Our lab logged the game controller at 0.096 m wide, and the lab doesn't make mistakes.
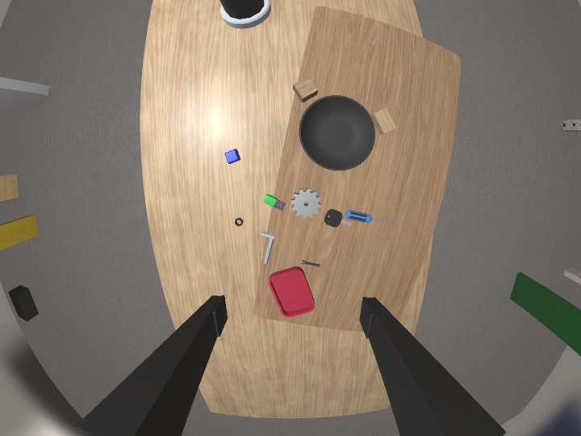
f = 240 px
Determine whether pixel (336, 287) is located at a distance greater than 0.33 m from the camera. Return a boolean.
true
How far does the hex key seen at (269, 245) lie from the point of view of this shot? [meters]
0.397 m
